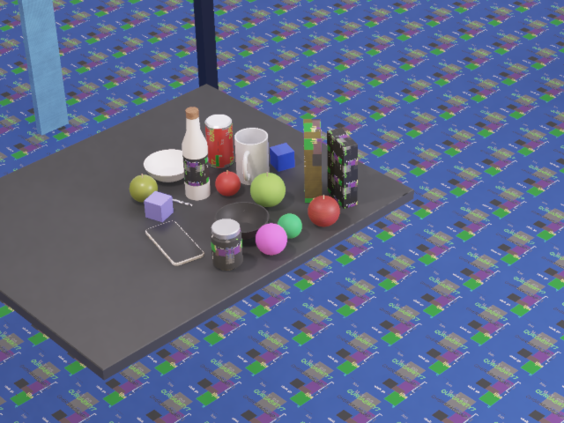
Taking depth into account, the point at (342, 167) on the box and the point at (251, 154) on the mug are 0.24 meters apart.
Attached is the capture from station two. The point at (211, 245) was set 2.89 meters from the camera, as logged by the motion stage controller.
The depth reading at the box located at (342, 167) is 3.04 meters.
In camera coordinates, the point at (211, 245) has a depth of 2.89 meters.
